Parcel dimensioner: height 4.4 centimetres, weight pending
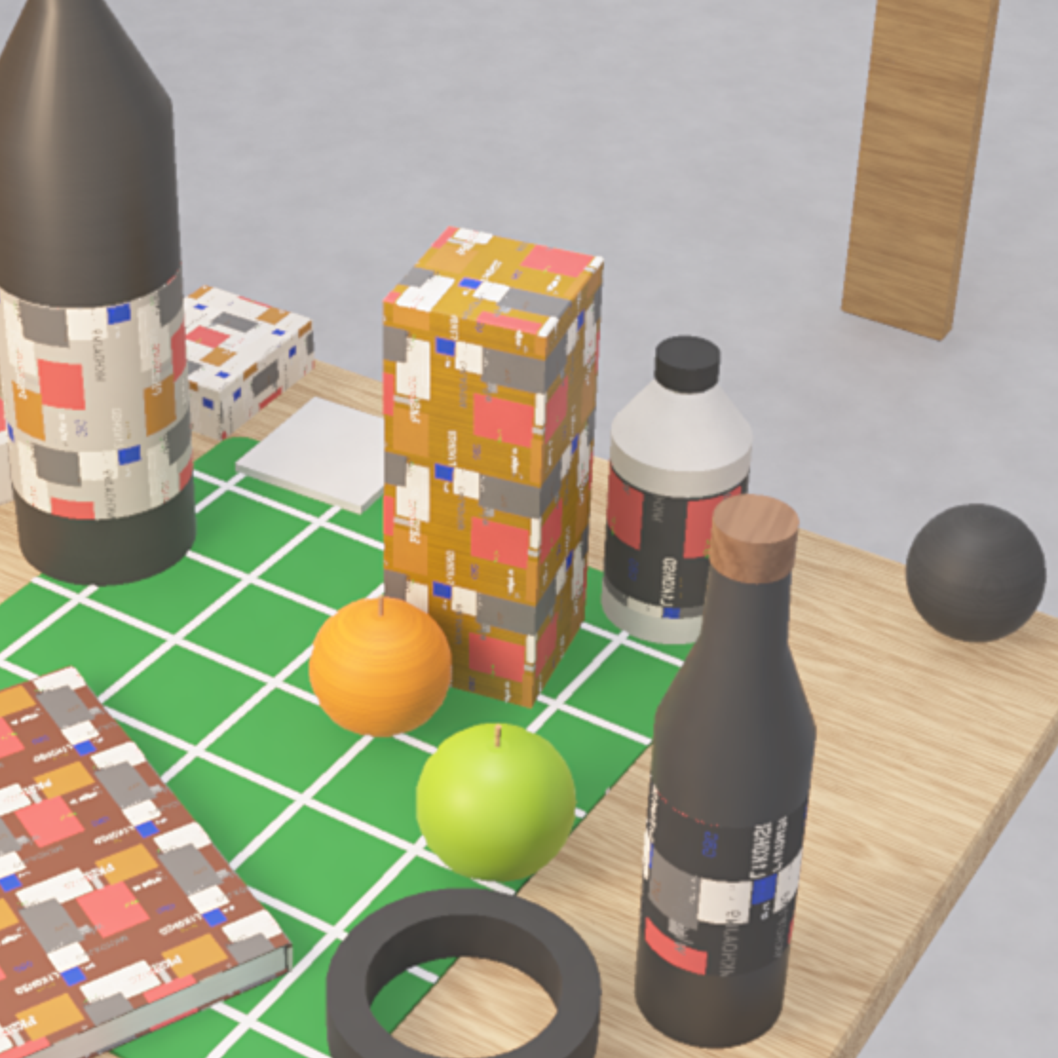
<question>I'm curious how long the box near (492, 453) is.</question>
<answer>Approximately 21.2 centimetres.</answer>
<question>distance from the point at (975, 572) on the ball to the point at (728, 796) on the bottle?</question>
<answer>Somewhere around 29.4 centimetres.</answer>
